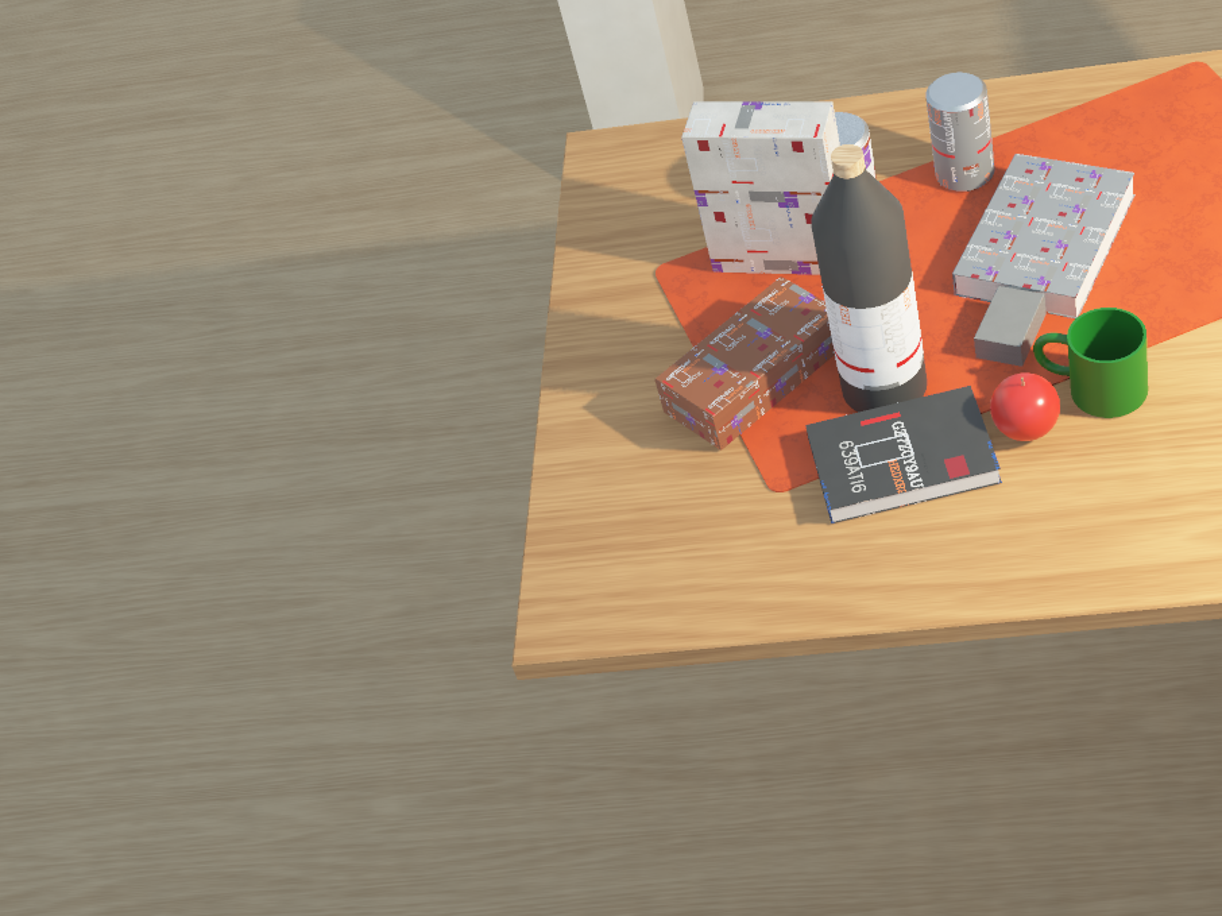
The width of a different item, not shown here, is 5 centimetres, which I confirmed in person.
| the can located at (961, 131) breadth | 7 centimetres |
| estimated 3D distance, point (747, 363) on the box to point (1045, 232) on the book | 36 centimetres |
